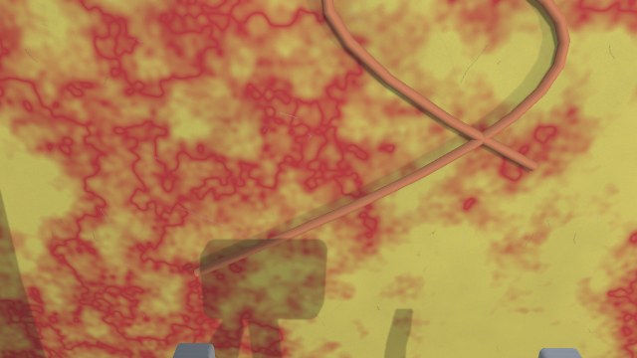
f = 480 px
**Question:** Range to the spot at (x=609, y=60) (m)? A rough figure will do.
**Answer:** Looks like 0.2 m.

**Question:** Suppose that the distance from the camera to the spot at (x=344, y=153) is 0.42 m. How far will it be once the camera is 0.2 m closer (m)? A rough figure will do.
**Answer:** That would be 0.22 m.

